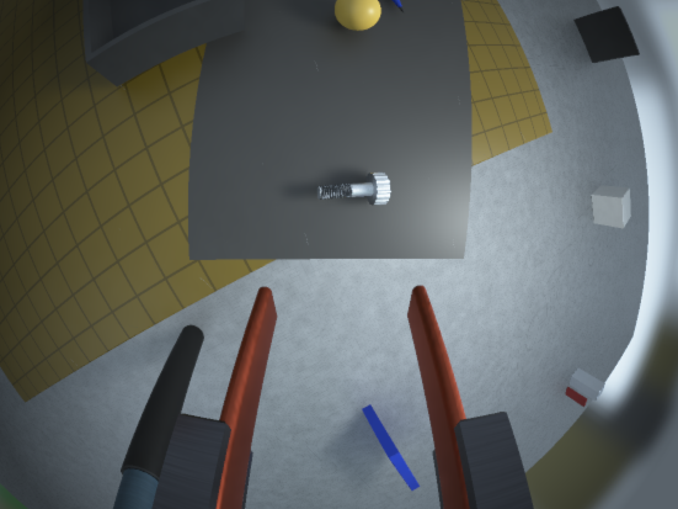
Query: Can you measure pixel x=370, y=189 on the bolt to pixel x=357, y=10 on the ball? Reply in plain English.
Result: Measured in 3D, the distance from pixel x=370, y=189 on the bolt to pixel x=357, y=10 on the ball is 22.1 centimeters.
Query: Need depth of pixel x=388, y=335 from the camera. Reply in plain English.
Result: The distance between the lens and pixel x=388, y=335 is 110.6 centimeters.
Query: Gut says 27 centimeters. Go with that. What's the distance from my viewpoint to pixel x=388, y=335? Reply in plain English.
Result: The camera sees pixel x=388, y=335 at a depth of 110.6 centimeters.
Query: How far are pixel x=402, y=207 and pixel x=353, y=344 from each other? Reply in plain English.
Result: A string stretched from pixel x=402, y=207 to pixel x=353, y=344 would measure 83.6 centimeters.
